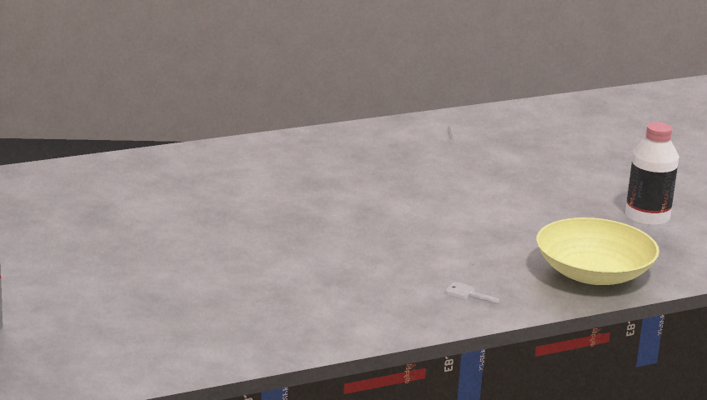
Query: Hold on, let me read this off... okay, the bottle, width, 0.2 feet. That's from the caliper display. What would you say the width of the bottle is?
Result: Based on your figure, 0.2 feet.
